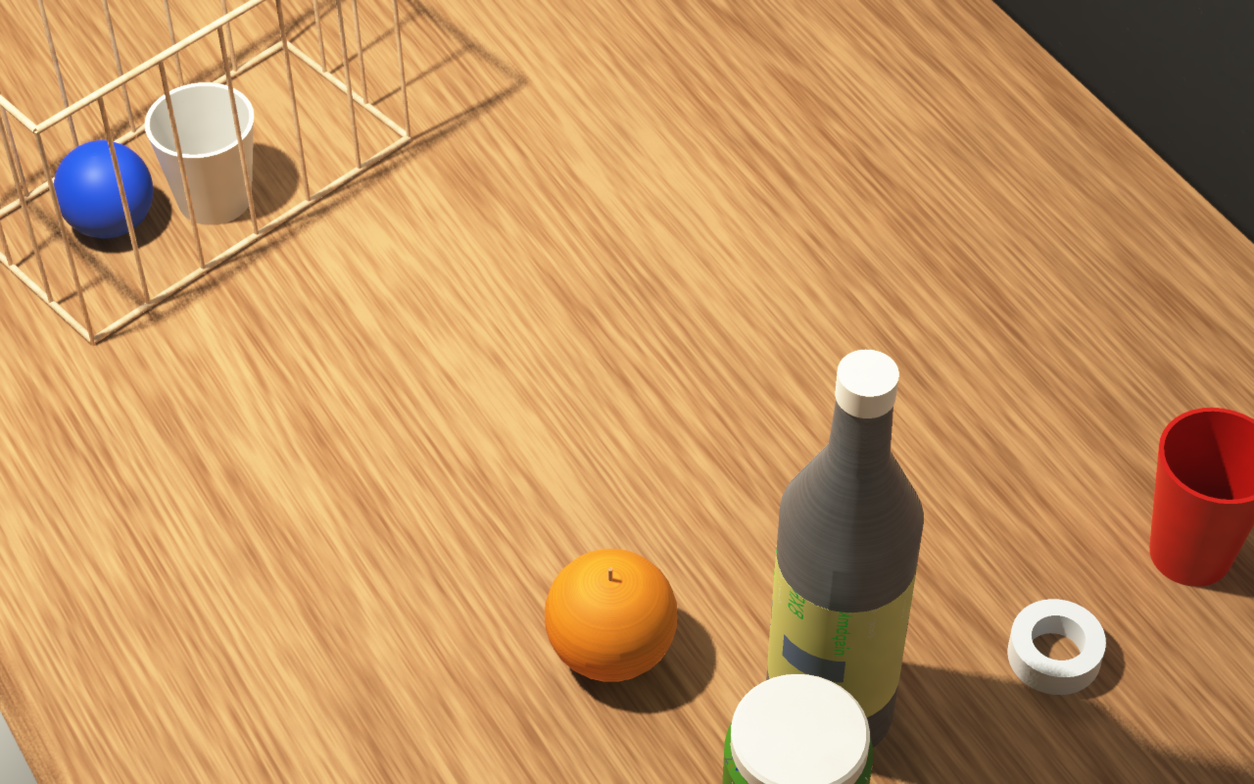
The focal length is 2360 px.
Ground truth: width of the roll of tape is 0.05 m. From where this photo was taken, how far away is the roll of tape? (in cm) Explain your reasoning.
Actual span: about 5.0 cm (as stated)
Edge pixels: (1010, 634), (1102, 659)
Span in the image = sqrt((1102 - 1010)^2 + (659 - 634)^2) = 95 px
Depth = focal length * actual span / span in the image = 2360 * 5.0 / 95 = 124.2 cm
